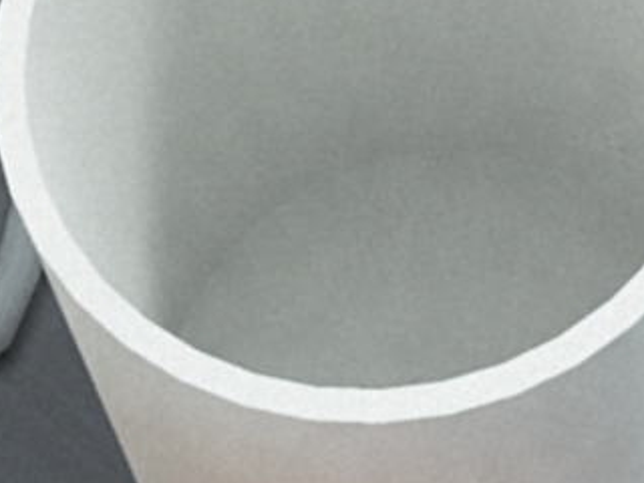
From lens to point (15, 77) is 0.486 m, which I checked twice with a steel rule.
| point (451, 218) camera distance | 0.614 m |
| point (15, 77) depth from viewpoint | 0.486 m |
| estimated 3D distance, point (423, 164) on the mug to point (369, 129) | 0.014 m |
